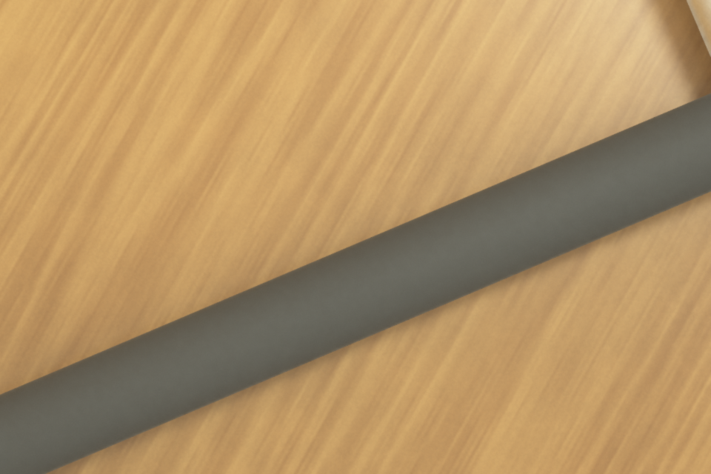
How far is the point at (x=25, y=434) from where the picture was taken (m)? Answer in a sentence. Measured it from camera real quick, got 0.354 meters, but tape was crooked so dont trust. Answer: The camera sees the point at (x=25, y=434) at a depth of 0.488 meters.
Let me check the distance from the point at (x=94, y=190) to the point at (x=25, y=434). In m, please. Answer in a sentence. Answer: The vector from the point at (x=94, y=190) to the point at (x=25, y=434) has a length of 0.073 meters.
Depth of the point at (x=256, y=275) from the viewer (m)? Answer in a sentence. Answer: The distance from the camera to the point at (x=256, y=275) is 0.514 meters.
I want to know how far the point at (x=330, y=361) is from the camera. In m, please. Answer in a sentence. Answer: The depth of the point at (x=330, y=361) is 0.514 meters.
